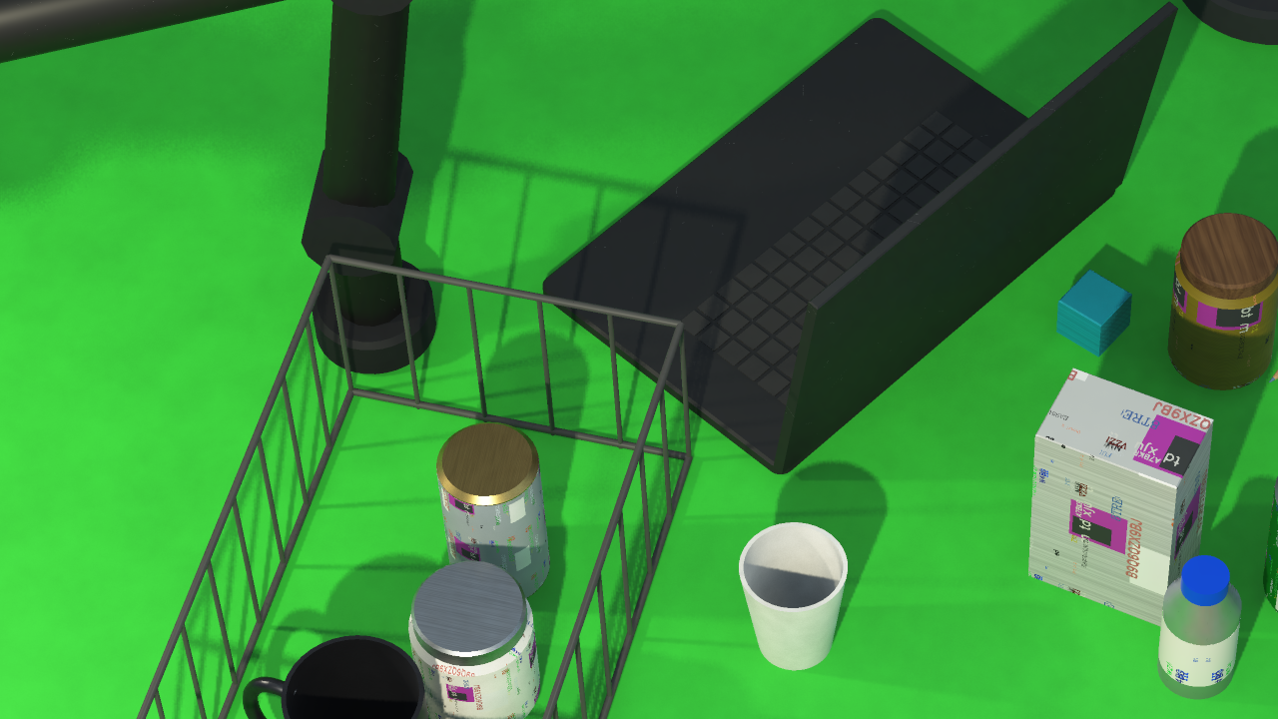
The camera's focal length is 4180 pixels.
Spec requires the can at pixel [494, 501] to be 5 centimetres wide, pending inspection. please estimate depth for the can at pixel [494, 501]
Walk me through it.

Real size ~ 6.5 cm
Edges: (443, 517), (543, 505)
Size in pixels = sqrt((543 - 443)**2 + (517 - 505)**2) = 101 px
Depth = focal length * real size / size in pixels = 4180 * 6.5 / 101 = 269.0 cm
